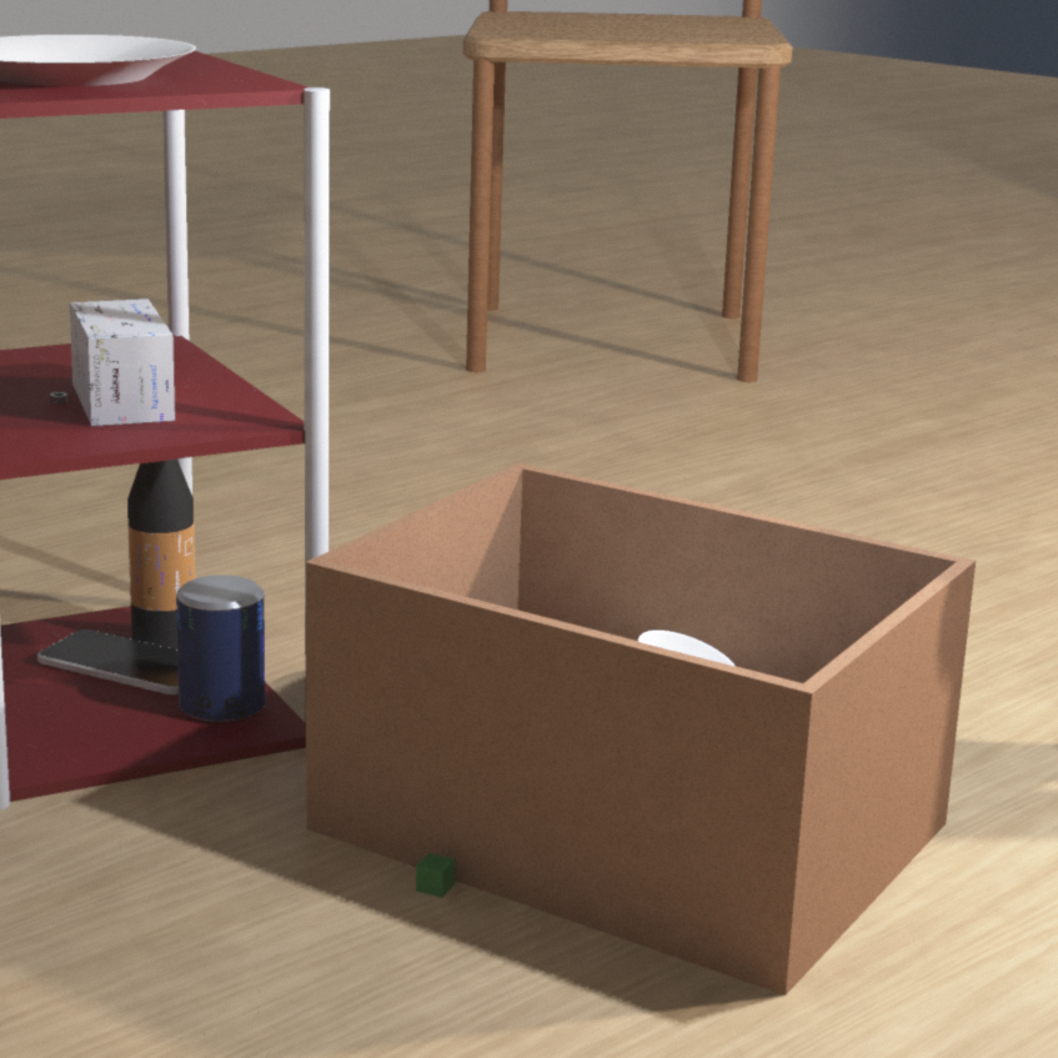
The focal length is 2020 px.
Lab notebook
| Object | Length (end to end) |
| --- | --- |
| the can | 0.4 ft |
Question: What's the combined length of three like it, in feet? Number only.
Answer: 1.2

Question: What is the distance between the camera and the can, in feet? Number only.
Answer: 5.4

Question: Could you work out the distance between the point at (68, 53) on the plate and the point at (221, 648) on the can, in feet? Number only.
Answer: 1.6

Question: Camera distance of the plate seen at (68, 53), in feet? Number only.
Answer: 5.3

